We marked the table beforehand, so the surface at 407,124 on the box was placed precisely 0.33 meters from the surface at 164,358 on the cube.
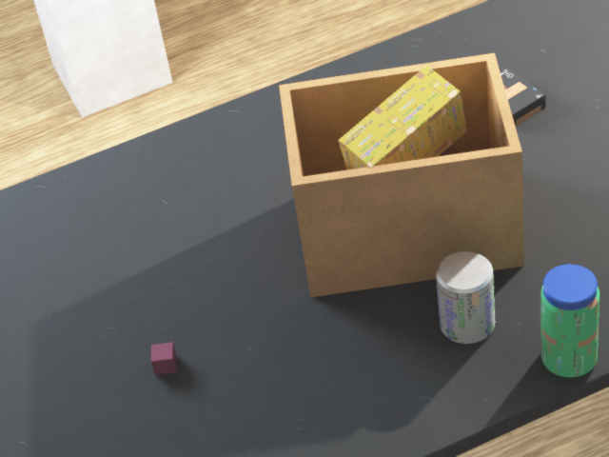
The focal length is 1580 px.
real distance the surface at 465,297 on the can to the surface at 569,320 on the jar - 0.11 meters.
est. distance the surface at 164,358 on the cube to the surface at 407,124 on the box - 0.33 meters.
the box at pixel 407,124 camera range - 1.52 meters.
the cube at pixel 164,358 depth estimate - 1.55 meters.
